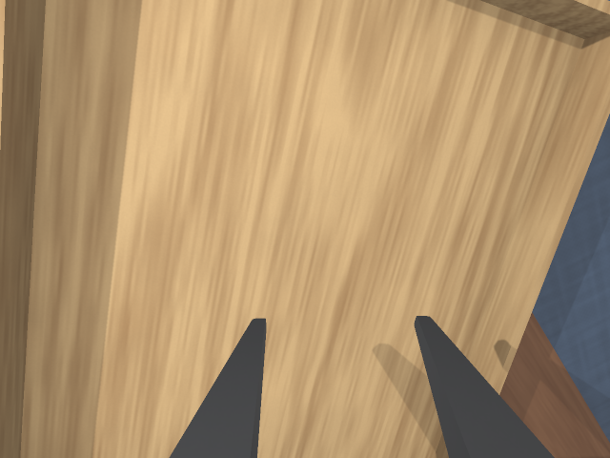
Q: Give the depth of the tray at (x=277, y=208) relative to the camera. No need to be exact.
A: Approx. 6 inches
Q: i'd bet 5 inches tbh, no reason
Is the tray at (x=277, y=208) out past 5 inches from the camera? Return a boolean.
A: True
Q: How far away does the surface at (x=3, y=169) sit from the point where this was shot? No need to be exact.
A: Approx. 5 inches
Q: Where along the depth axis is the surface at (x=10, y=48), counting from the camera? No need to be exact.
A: Approx. 4 inches
